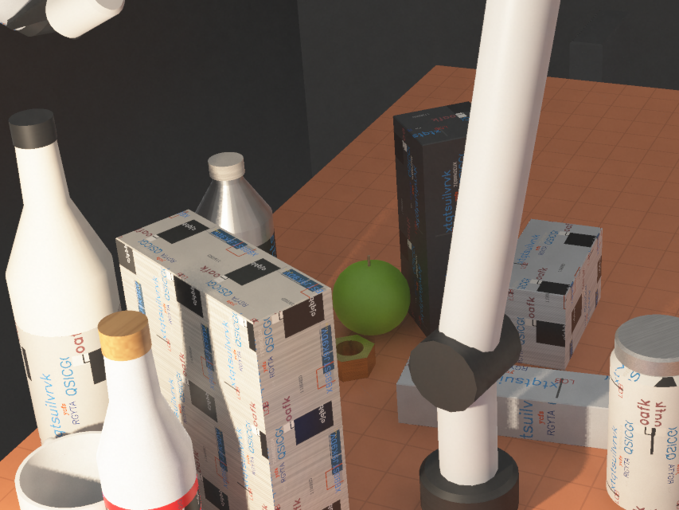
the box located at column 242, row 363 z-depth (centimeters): 84
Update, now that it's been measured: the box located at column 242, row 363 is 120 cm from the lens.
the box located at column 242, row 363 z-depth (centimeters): 120
